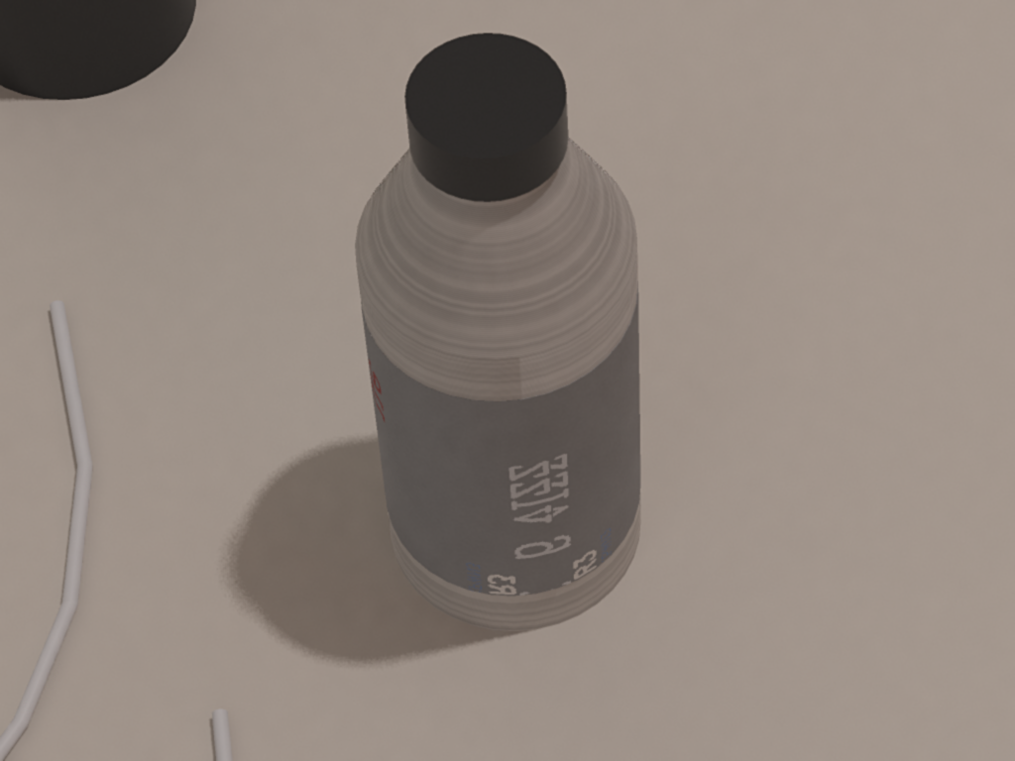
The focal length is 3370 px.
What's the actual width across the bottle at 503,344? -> 54mm.
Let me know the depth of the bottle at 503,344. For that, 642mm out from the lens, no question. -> 642mm.
